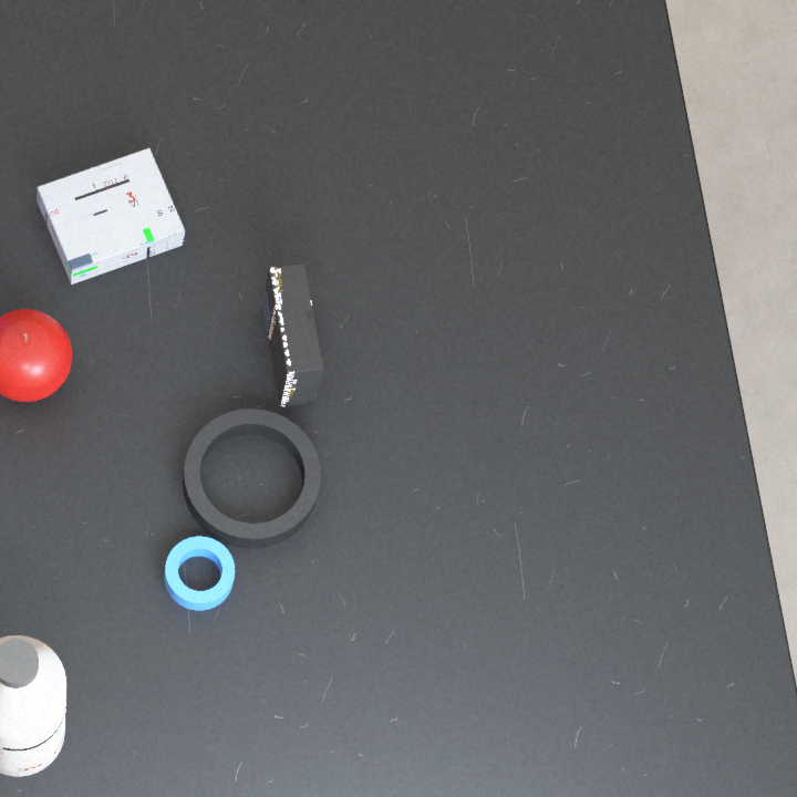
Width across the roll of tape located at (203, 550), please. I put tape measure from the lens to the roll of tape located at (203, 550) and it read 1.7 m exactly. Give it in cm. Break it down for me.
Distance ≈ 170.0 cm (given)
Endpoints: (165, 573), (234, 573)
Span in pixels = 234 - 165 = 69 px
Focal length ≈ 3070 px
Actual span = distance × span in pixels / focal length = 170.0 × 69 / 3070 = 3.8 cm
